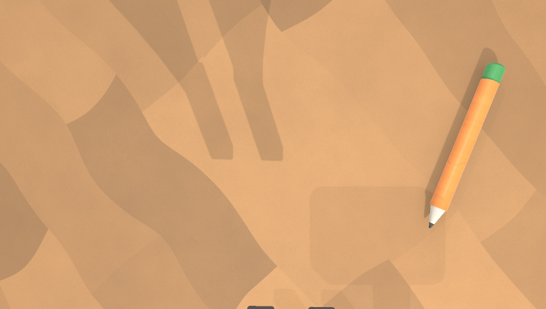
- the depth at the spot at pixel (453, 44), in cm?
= 20
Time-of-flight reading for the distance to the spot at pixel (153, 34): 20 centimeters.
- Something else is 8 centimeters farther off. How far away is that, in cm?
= 28
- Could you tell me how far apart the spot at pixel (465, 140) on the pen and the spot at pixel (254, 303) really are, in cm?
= 13.7
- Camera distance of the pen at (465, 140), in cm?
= 19.4
